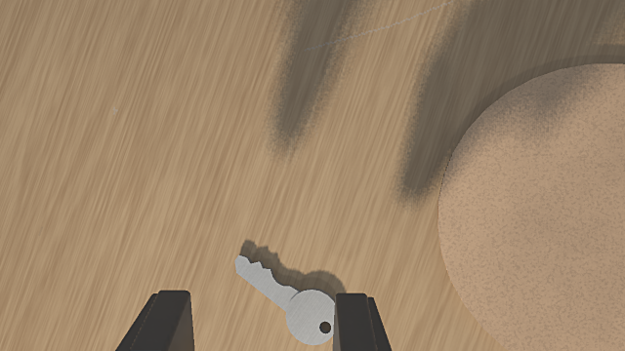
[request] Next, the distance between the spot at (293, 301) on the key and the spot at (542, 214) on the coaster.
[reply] About 8.5 cm, straight-line.
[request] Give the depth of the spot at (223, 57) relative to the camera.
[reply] I'd estimate 17.8 cm.
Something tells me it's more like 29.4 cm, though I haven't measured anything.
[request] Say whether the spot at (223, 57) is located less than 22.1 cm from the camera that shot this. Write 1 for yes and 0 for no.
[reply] 1
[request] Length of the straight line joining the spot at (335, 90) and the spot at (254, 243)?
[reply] approx 6.2 cm
